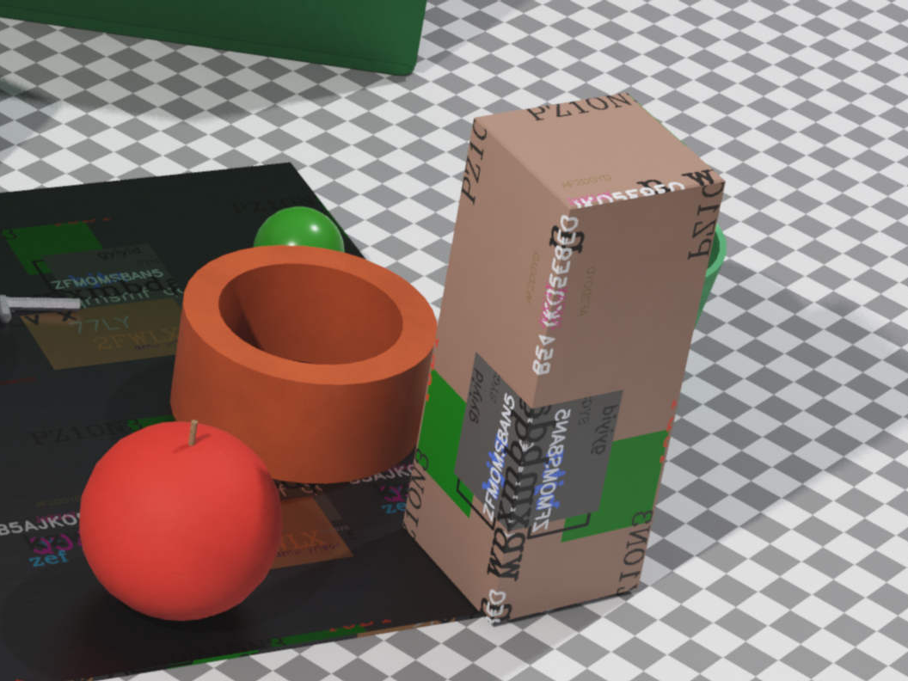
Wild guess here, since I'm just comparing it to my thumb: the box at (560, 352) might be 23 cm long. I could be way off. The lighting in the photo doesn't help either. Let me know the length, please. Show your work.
Depth ≈ 149.7 cm
Endpoints: (518, 617), (609, 95)
Size in pixels = √((609 − 518)² + (617 − 95)²) = 530 px
Focal length ≈ 3900 px
True size = depth × size in pixels / focal length = 149.7 × 530 / 3900 = 20.3 cm
